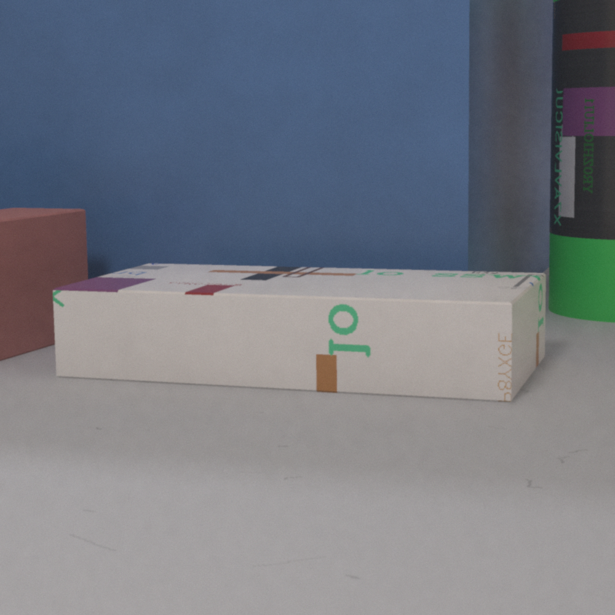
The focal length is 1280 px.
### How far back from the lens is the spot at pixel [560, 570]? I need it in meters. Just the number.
0.28

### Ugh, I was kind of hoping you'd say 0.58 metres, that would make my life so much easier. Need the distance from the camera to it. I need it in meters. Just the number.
0.28

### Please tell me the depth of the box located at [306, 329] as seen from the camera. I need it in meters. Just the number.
0.47

